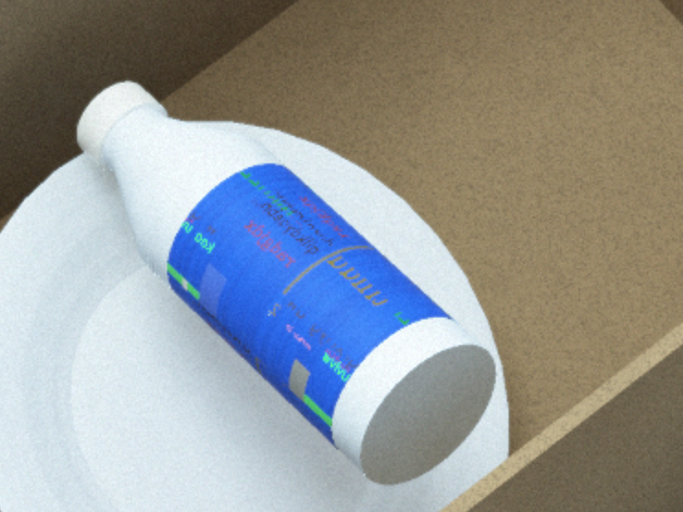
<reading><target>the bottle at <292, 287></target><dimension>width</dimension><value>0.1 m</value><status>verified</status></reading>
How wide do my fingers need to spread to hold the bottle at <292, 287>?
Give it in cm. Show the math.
Physical span ≈ 10.0 cm (given)
Answer: 10.0 cm
